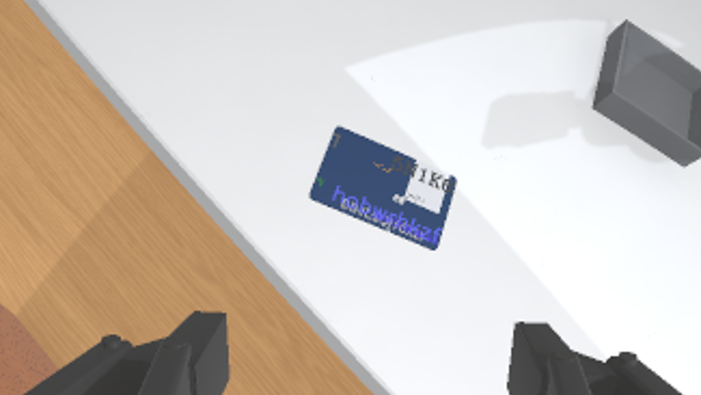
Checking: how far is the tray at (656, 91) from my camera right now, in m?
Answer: The range from the camera to the tray at (656, 91) is 0.509 m.
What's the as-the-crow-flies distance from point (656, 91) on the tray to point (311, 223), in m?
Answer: Measured in 3D, the distance from point (656, 91) on the tray to point (311, 223) is 0.32 m.
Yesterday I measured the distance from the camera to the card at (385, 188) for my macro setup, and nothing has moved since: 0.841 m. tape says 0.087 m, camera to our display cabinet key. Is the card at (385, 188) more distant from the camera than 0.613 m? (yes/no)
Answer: yes
